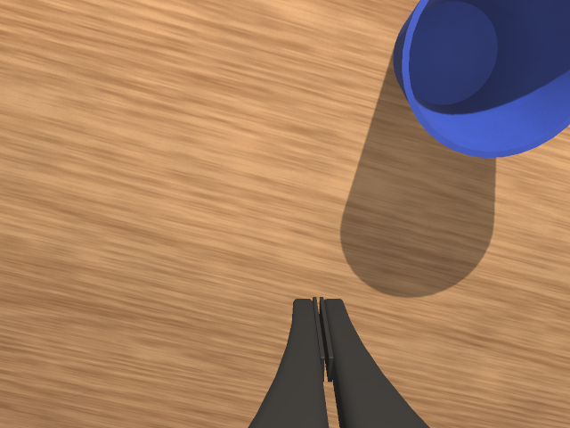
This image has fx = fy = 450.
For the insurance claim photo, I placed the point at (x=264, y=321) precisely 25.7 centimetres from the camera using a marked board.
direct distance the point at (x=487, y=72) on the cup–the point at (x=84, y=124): 19.2 centimetres
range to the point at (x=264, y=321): 25.7 centimetres
